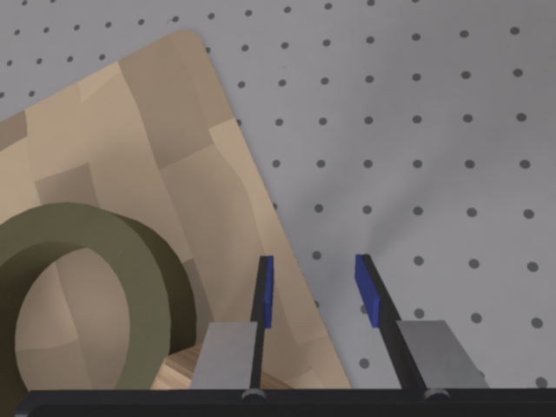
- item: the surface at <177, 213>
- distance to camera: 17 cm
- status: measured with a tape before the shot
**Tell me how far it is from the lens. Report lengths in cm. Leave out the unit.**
17

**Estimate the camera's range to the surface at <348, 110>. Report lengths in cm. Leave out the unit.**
17

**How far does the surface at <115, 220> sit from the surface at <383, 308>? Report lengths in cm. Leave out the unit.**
11

